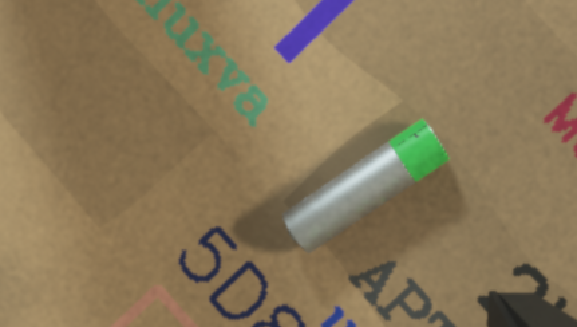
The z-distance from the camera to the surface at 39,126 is 0.27 m.
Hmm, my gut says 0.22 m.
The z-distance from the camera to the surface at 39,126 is 0.27 m.
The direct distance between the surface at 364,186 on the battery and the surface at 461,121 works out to 0.04 m.
